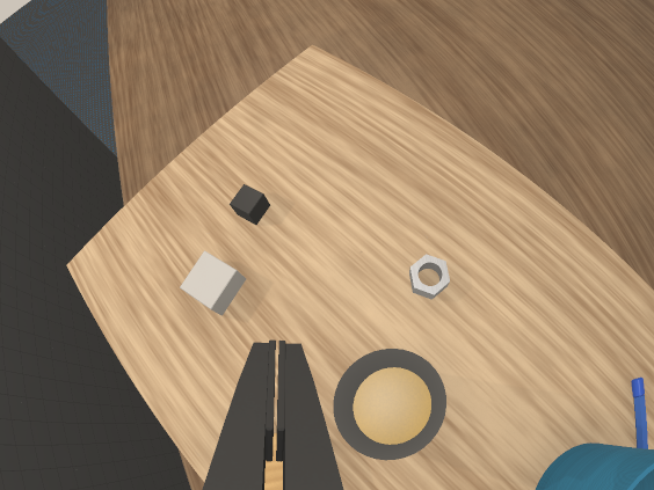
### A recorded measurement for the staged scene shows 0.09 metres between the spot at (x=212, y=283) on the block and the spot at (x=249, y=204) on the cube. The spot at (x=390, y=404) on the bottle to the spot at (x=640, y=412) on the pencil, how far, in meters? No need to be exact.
0.3

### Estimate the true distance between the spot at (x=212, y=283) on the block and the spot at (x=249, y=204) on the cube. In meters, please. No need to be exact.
0.09

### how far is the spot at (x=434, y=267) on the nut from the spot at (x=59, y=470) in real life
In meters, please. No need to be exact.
0.83

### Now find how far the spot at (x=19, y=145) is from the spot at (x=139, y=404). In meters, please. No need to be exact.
0.88

